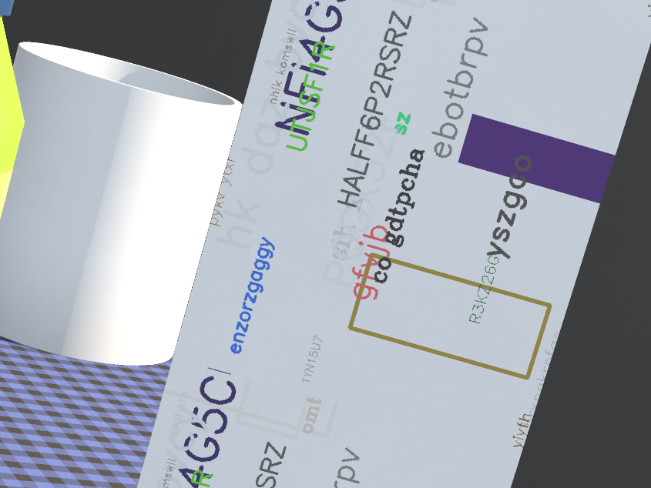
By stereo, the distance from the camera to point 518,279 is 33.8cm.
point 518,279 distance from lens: 33.8cm
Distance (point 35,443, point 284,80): 29.5cm
